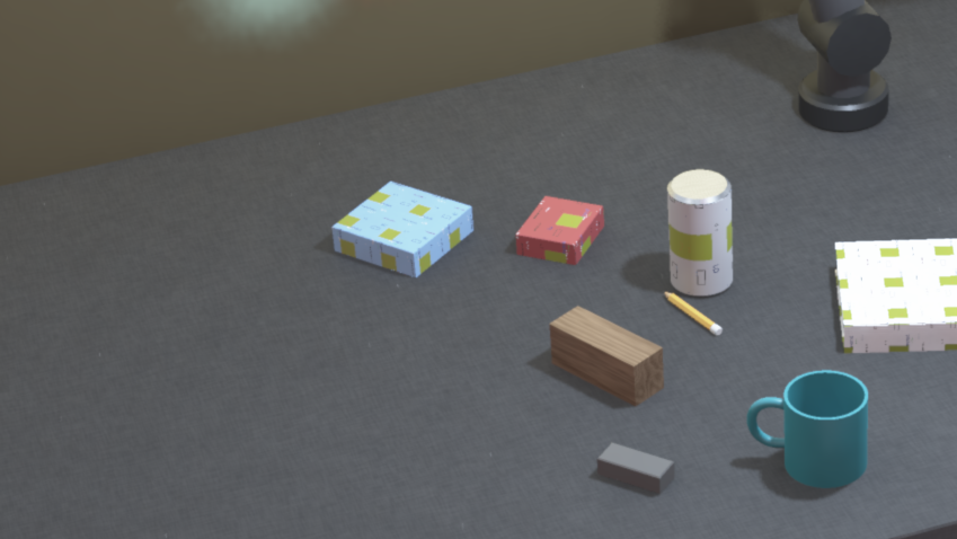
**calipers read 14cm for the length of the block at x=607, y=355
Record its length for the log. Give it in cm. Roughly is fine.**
14

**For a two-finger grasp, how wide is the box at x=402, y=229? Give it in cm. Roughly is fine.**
13

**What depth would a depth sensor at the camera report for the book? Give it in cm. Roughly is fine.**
302

